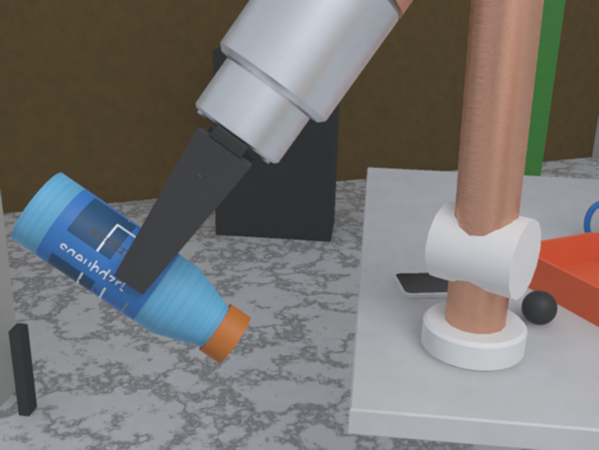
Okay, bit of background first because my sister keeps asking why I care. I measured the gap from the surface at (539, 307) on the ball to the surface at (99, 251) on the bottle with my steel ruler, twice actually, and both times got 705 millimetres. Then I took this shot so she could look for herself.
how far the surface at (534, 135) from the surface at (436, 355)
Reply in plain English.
In the real scene, the surface at (534, 135) and the surface at (436, 355) are separated by 1891 millimetres, point to point.
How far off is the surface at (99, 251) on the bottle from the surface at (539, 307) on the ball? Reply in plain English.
The straight-line distance between the surface at (539, 307) on the ball and the surface at (99, 251) on the bottle is 705 millimetres.
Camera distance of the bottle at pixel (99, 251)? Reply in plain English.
Along the camera's viewing axis, the bottle at pixel (99, 251) is 392 millimetres out.
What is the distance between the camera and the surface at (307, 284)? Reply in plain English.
Relative to the camera, the surface at (307, 284) sits at a depth of 3314 millimetres.
